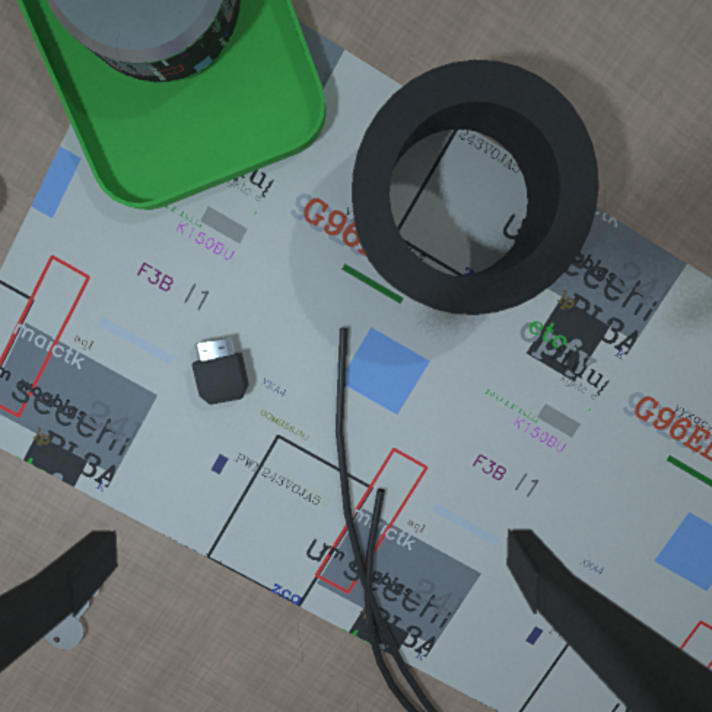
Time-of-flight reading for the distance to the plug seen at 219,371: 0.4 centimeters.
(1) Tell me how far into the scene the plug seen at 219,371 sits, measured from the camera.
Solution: It looks closer to 29.3 centimeters, so I'd double-check that 0.4 centimeters.
